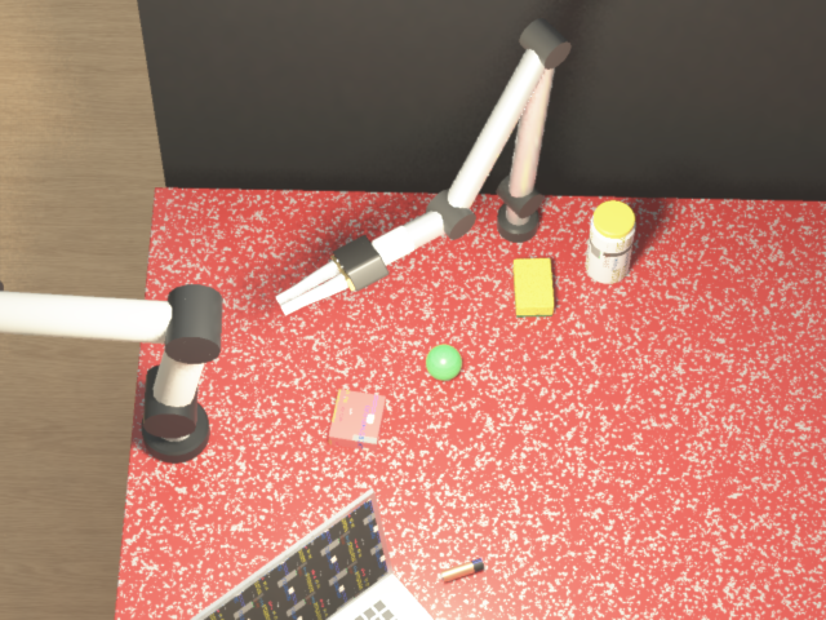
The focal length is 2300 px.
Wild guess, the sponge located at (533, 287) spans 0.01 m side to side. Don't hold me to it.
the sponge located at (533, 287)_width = 0.06 m.
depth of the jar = 3.6 m.
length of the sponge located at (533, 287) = 0.1 m.
